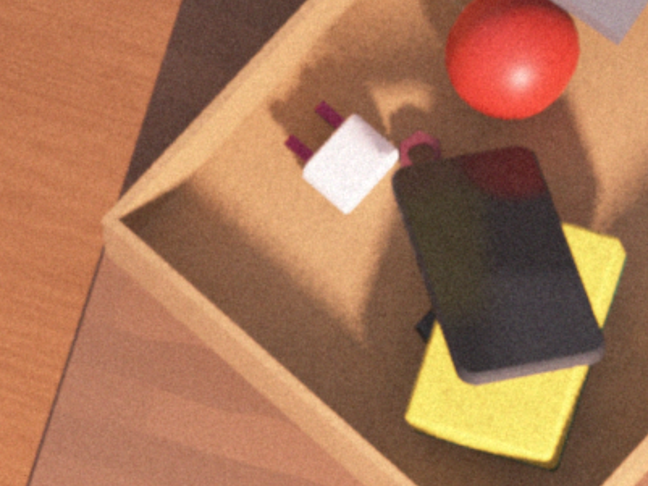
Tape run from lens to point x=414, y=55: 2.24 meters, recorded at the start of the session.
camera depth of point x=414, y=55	2.24 meters
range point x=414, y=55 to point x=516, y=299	0.12 meters
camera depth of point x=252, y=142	2.23 meters
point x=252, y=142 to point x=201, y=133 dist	0.05 meters
